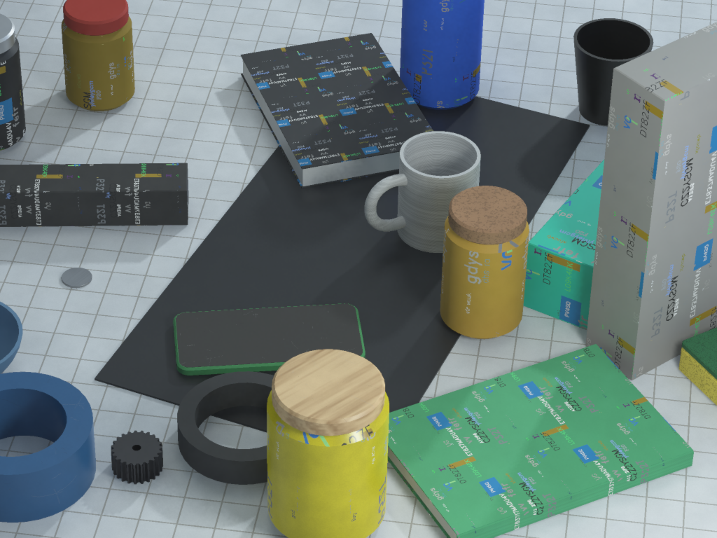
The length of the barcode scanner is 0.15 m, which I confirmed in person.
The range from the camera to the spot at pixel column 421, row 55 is 2.1 m.
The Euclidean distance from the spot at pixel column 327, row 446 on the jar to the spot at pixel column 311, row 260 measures 0.4 m.
